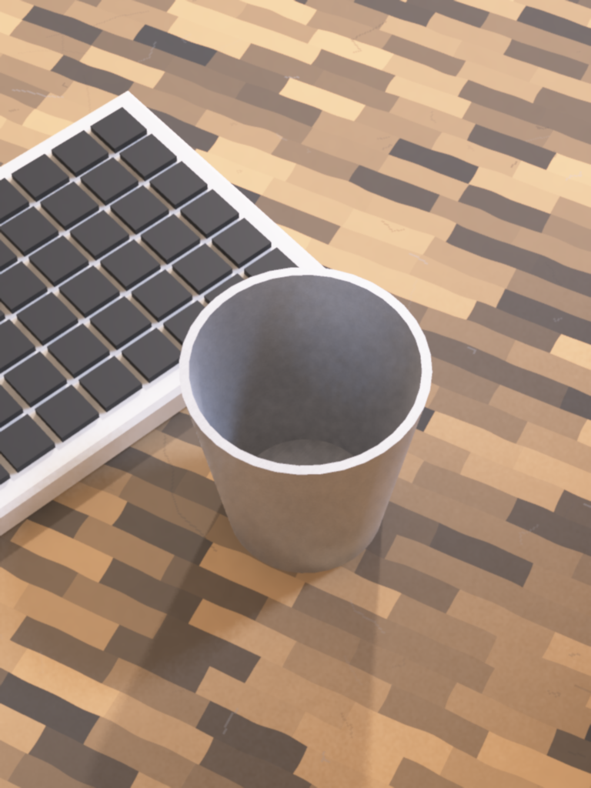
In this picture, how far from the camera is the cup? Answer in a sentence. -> The depth at the cup is 57.7 cm.
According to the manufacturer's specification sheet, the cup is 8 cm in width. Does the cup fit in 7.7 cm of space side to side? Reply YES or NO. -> NO.
